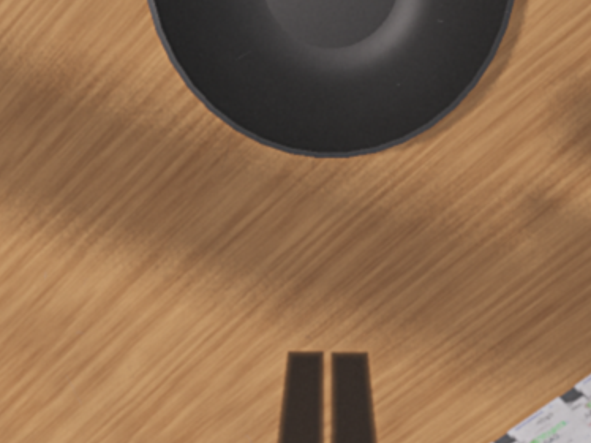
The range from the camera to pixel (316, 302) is 15.1 in.
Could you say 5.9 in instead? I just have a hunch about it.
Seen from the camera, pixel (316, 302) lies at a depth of 15.1 in.
